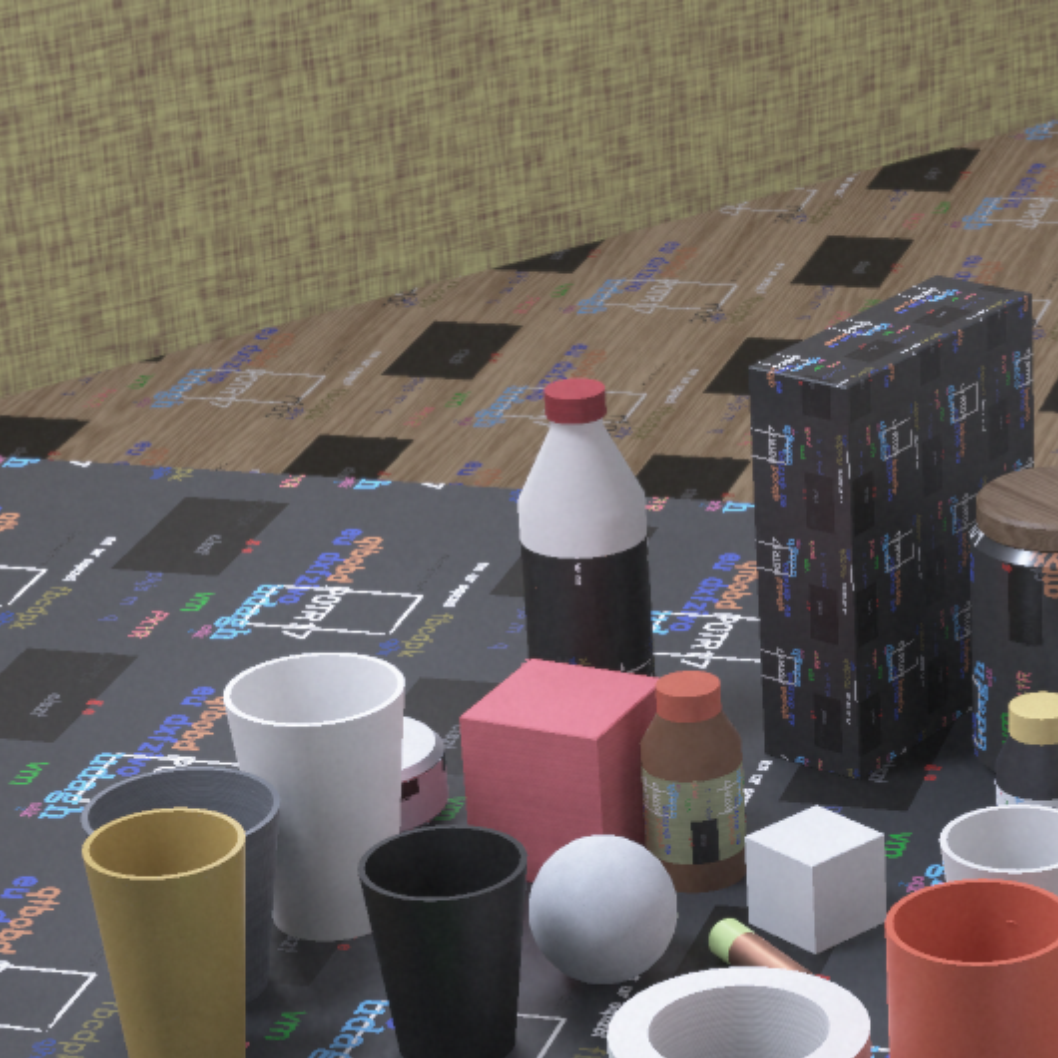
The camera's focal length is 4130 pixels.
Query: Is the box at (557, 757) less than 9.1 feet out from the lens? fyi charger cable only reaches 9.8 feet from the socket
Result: Yes.
